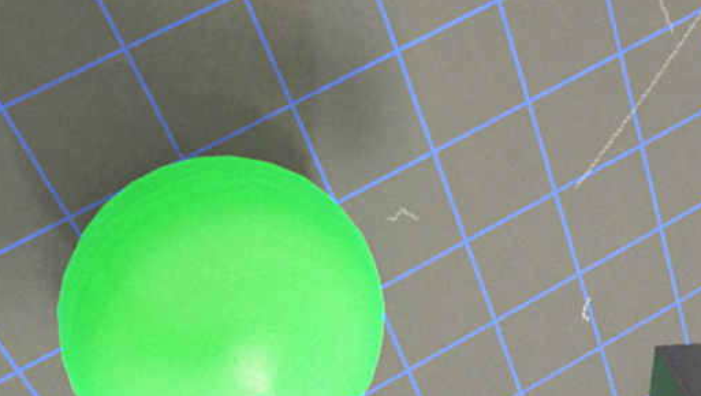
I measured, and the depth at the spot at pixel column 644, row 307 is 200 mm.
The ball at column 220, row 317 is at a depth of 115 mm.
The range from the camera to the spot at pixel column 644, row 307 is 200 mm.
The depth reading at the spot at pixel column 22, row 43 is 138 mm.
